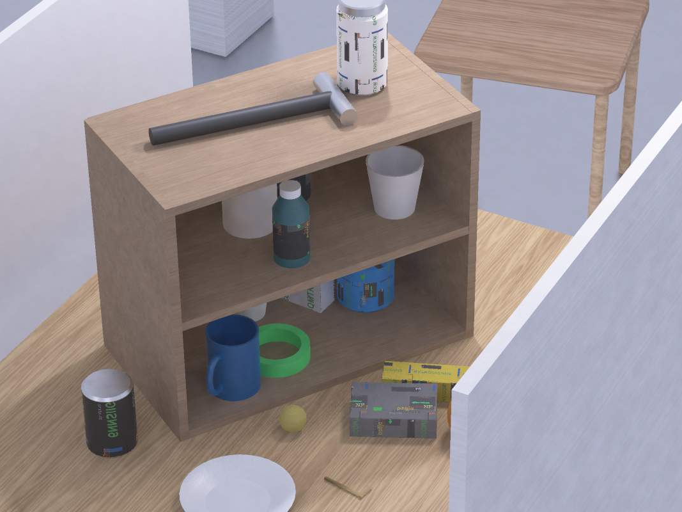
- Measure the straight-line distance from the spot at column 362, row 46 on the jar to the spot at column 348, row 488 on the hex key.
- 0.62 m.
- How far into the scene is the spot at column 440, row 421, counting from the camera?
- 3.23 m.
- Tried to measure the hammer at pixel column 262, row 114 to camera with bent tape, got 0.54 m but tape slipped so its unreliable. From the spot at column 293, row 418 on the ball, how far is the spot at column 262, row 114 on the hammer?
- 0.44 m.
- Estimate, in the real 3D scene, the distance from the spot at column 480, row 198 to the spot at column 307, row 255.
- 1.9 m.
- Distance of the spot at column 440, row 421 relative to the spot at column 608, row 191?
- 1.94 m.
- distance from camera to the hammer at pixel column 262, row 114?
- 3.13 m.
